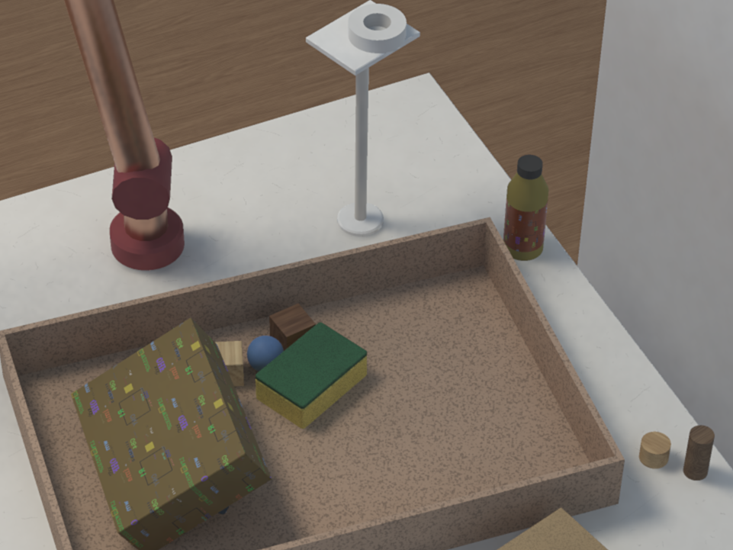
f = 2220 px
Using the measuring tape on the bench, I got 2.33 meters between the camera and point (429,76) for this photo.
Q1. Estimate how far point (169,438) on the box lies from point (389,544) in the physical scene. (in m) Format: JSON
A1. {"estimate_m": 0.21}

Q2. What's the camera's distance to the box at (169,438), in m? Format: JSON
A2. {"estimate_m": 1.87}

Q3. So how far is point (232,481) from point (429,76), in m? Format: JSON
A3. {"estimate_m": 0.64}

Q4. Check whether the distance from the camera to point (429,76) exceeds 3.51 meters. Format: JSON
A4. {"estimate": false}

